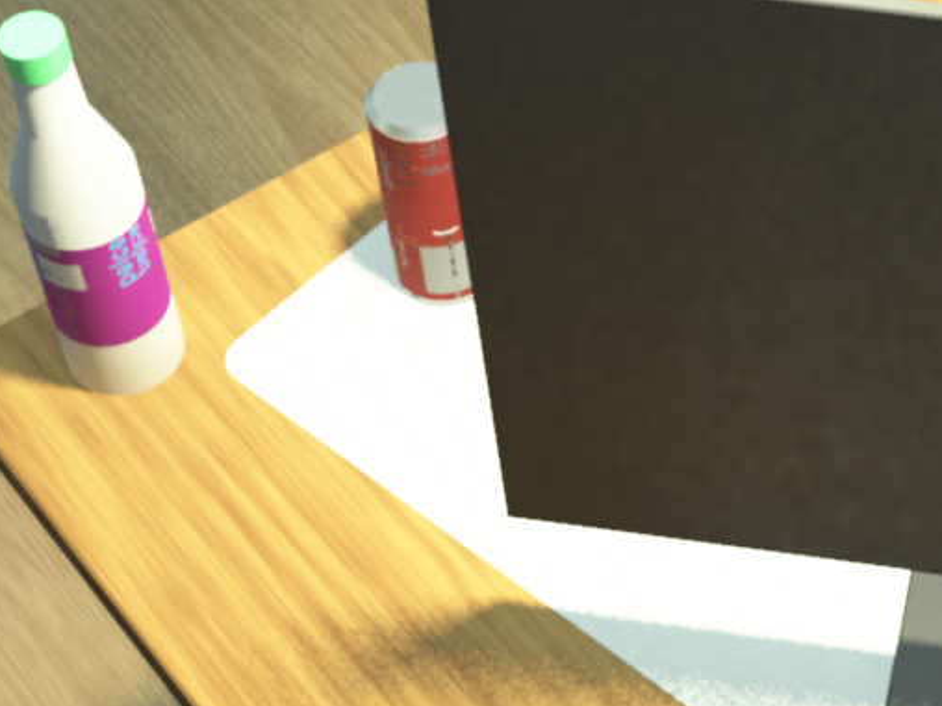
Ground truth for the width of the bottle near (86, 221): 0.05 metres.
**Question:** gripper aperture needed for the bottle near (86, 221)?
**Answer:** 0.05 metres.

